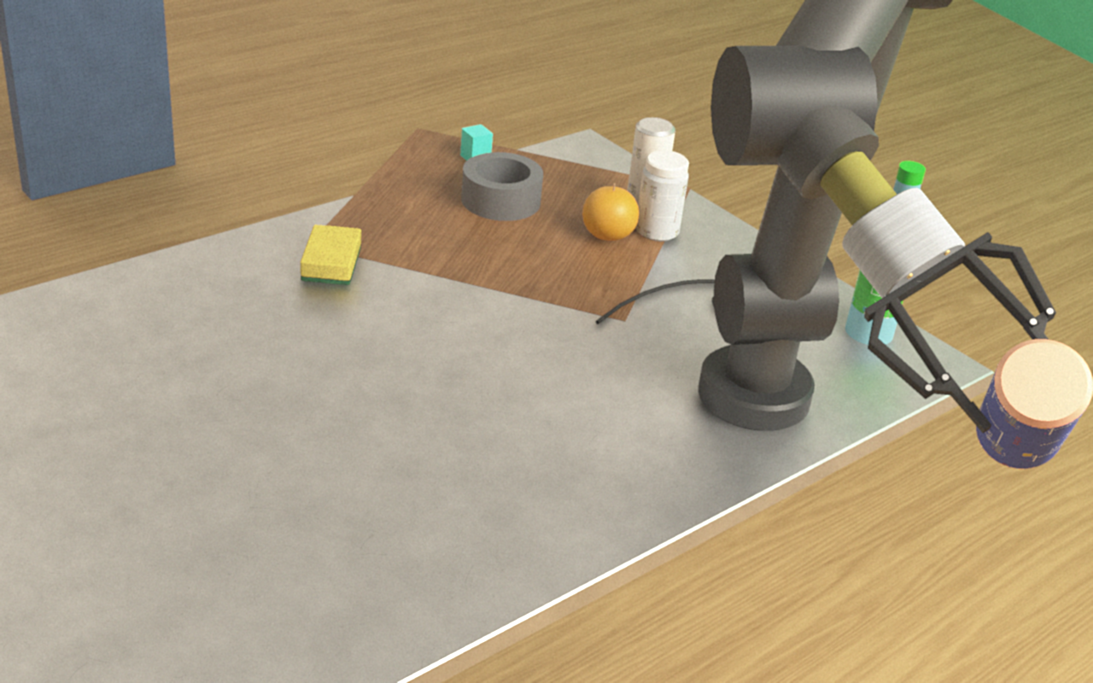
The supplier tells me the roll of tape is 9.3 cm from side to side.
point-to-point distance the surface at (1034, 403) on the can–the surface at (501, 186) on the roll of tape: 86.7 cm
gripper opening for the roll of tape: 9.3 cm
